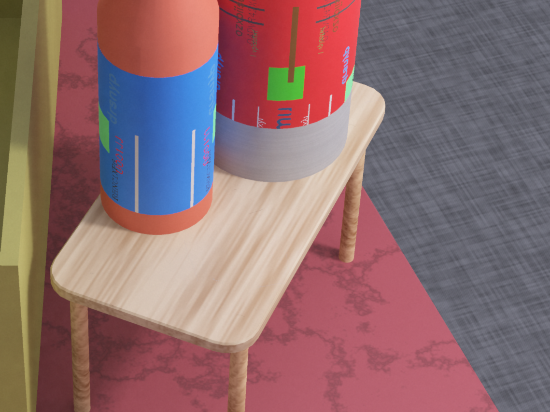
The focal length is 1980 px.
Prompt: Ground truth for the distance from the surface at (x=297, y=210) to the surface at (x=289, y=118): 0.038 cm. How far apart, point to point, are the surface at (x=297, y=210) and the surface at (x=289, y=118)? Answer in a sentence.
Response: Roughly 5.3 cm. The 0.038 cm figure must have the wrong number or unit.

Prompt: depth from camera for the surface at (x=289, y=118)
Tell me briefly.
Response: Around 105.6 cm.

